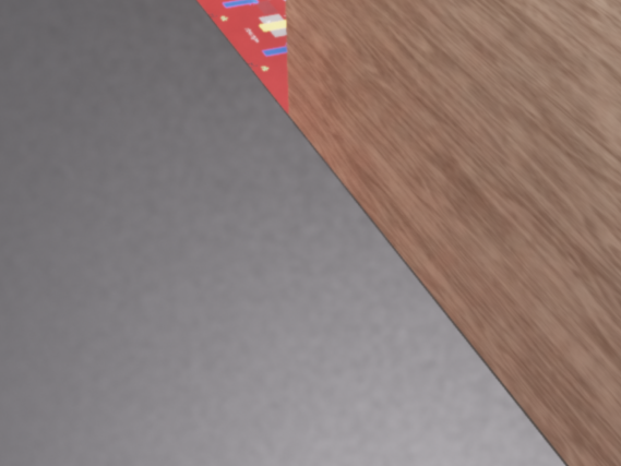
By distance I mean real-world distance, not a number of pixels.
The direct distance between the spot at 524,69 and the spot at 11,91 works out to 0.399 metres.
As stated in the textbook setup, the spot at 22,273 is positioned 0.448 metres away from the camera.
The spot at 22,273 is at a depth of 0.448 metres.
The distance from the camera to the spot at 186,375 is 0.403 metres.
